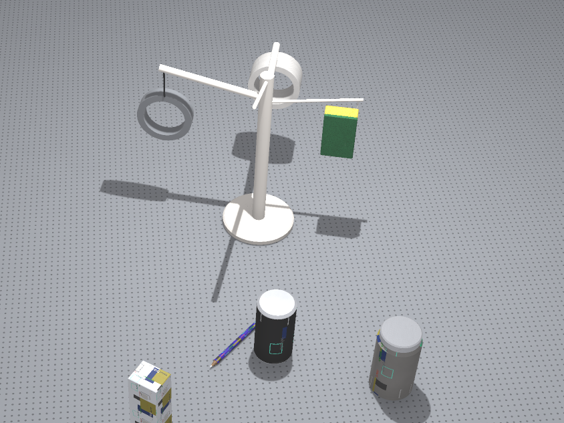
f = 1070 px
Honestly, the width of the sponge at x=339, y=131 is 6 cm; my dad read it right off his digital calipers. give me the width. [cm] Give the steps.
Actual size: about 6.0 cm, as given
There's nothing to calculate: the width is 6.0 cm.
